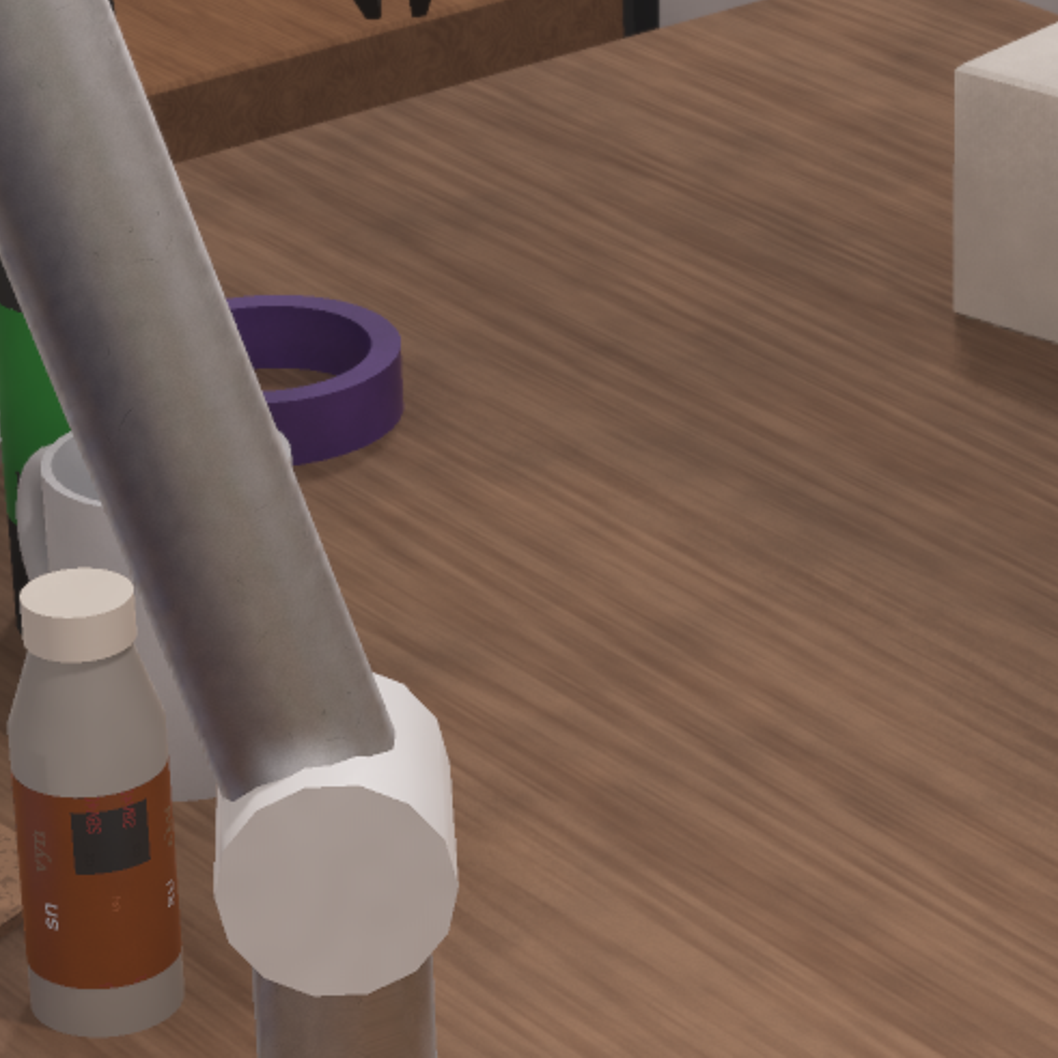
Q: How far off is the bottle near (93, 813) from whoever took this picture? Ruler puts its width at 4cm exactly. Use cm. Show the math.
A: Physical span = 4.0 cm (given)
Endpoints: (13, 808), (170, 796)
Span in pixels = √((170 - 13)² + (808 - 796)²) = 157 px
Focal length ≈ 4840 px
Depth = focal length · physical span / span in pixels = 4840 · 4.0 / 157 = 123.3 cm
